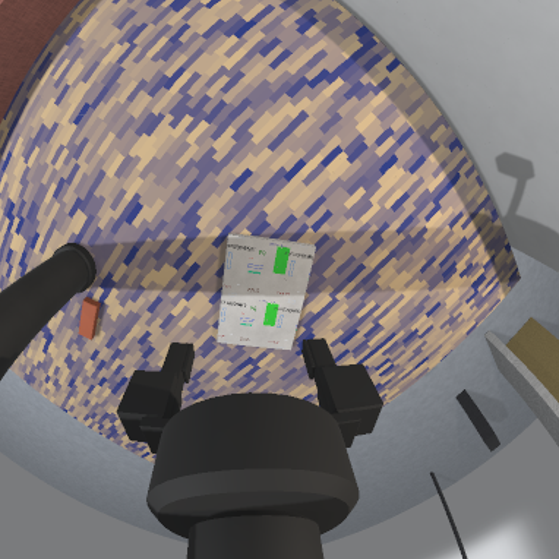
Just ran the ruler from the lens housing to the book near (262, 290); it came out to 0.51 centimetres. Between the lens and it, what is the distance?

I think there's been a mix-up: it looks like 45.4 centimetres, not 0.51 centimetres.

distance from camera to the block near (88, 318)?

Around 43.7 centimetres.

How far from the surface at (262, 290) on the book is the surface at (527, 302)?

Around 223.5 centimetres.

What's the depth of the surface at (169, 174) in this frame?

Around 37.7 centimetres.

